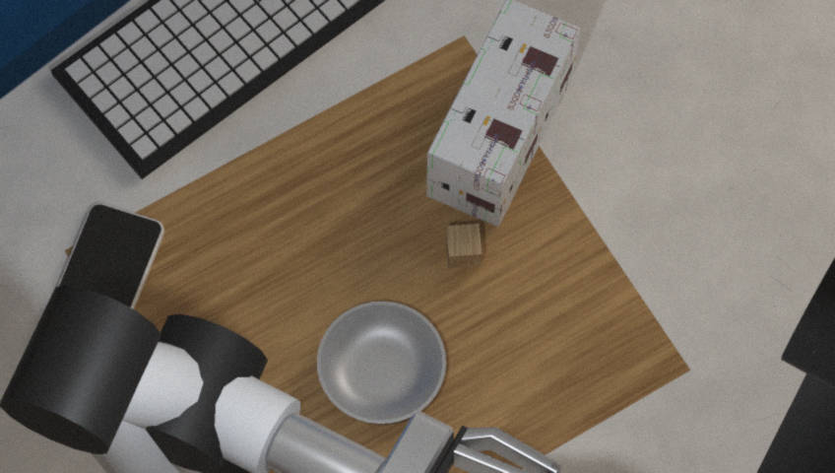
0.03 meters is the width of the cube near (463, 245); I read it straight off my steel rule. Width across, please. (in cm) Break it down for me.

True size ≈ 3.0 cm, as given
There's nothing to calculate: the width is 3.0 cm.
